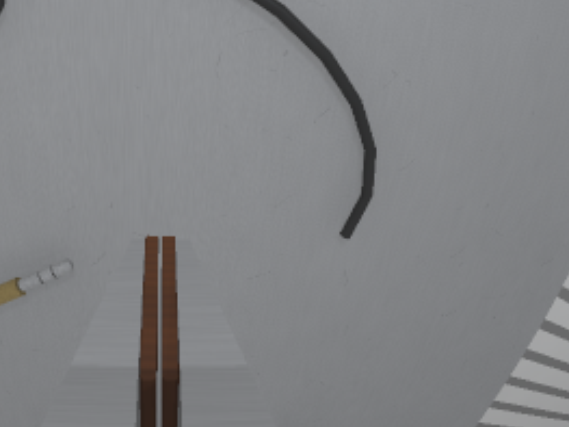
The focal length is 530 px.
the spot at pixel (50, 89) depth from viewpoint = 0.19 m
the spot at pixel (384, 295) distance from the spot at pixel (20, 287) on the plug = 0.2 m
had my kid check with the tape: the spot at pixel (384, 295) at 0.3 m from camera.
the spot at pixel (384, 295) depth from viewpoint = 0.3 m
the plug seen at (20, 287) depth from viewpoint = 0.23 m
